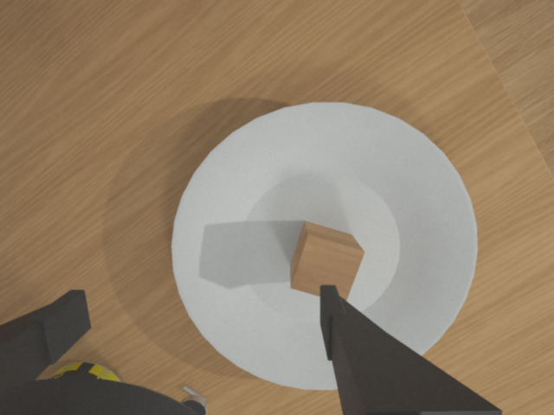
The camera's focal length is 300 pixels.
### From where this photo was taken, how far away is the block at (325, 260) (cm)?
18.9 cm

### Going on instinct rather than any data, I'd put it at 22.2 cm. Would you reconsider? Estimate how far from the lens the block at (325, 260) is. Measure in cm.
18.9 cm

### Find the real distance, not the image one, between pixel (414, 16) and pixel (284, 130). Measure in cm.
11.2 cm

